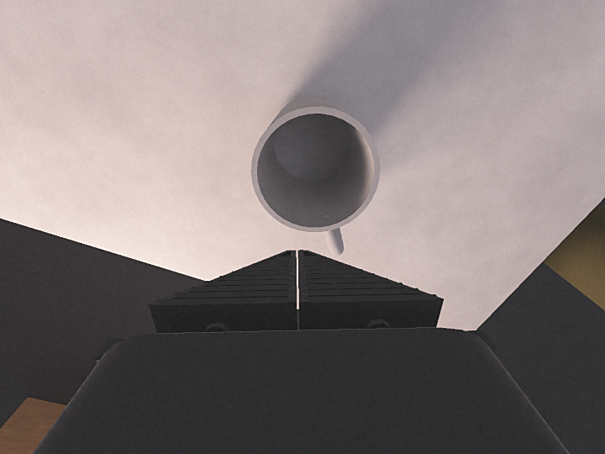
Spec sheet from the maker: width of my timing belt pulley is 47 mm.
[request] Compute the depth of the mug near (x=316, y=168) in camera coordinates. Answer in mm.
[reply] 224 mm
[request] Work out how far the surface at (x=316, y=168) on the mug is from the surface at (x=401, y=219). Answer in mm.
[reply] 89 mm
